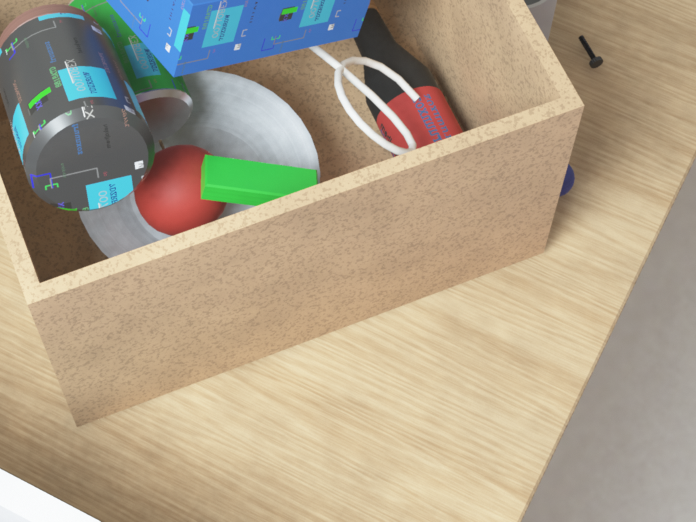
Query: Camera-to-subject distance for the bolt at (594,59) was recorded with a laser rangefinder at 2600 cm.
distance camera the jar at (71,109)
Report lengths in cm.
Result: about 98.7 cm
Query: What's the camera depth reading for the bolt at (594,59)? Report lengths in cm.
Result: That 2600 cm doesn't fit this picture. I'd estimate 132.4 cm.
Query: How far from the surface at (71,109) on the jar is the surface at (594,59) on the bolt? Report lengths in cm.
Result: about 52.3 cm
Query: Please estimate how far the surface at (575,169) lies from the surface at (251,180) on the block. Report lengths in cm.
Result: about 31.7 cm
